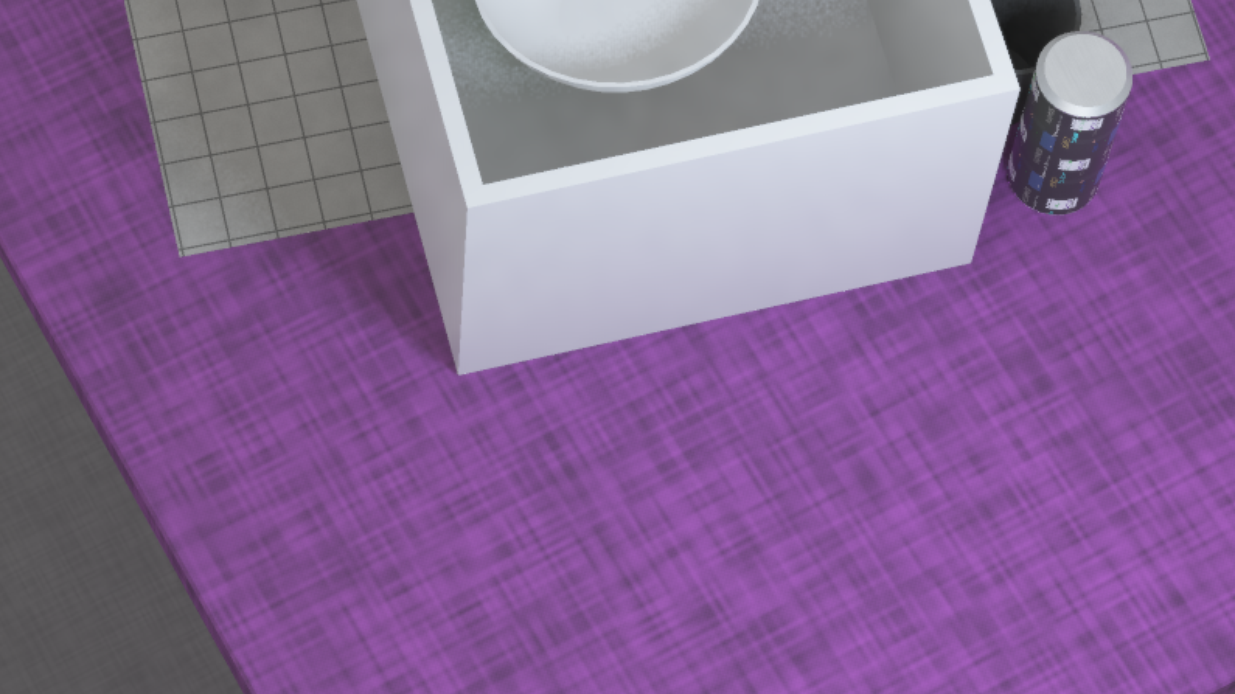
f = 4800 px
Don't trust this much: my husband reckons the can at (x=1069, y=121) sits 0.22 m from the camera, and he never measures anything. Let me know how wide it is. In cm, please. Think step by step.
Depth: about 264.6 cm
Endpoints: (1024, 108), (1114, 137)
Size in pixels = sqrt((1114 - 1024)^2 + (137 - 108)^2) = 95 px
Physical size = depth * size in pixels / focal length = 264.6 * 95 / 4800 = 5.2 cm
